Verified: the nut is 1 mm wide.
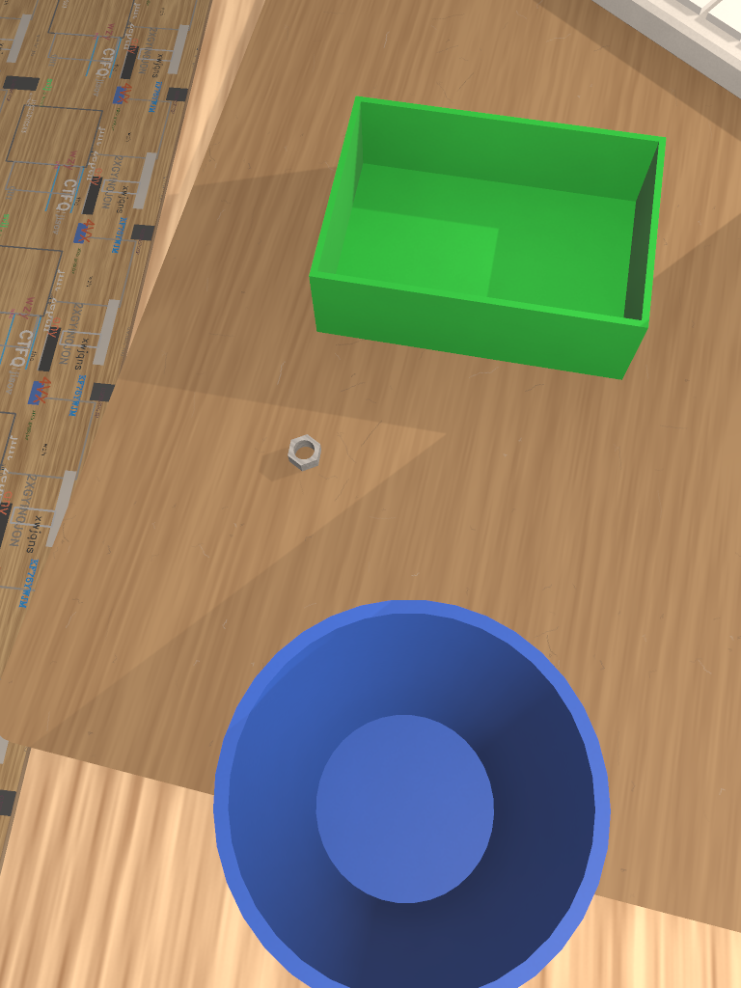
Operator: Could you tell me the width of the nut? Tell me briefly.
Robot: 1 mm can't be right. It looks like about 1 cm.
